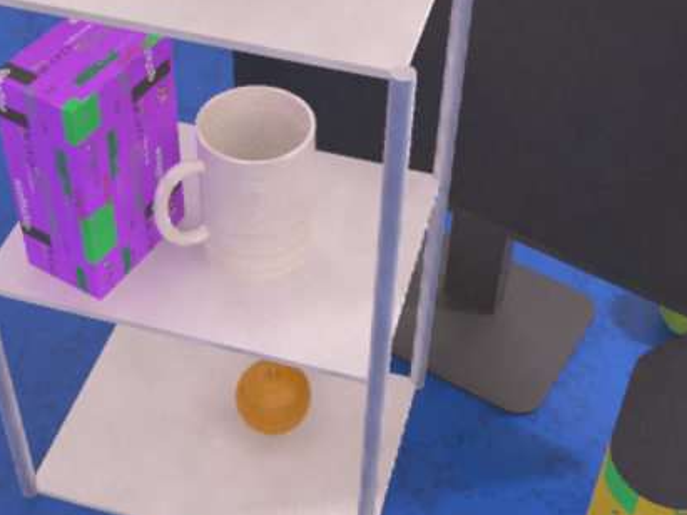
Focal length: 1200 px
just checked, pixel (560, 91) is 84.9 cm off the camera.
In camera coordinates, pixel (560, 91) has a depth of 84.9 cm.
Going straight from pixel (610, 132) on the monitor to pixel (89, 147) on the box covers 37.9 cm.
